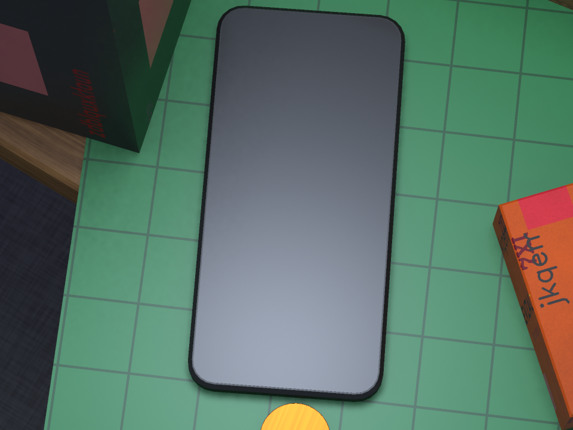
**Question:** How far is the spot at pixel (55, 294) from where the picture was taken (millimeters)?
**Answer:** 1595 mm

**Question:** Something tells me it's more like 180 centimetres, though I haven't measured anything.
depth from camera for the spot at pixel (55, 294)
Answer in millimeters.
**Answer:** 1595 mm

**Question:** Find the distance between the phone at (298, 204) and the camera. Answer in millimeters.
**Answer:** 869 mm

